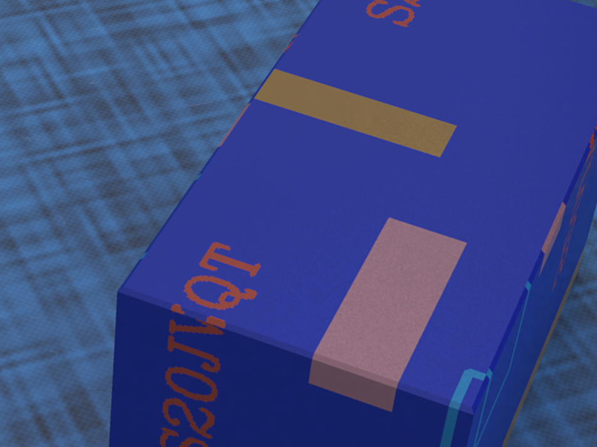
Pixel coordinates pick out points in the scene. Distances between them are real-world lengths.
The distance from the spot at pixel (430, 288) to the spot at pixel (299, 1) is 21 cm.
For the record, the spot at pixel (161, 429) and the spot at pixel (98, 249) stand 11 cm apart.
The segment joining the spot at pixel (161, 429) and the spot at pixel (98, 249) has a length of 11 cm.
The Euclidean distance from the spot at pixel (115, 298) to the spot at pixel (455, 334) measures 13 cm.
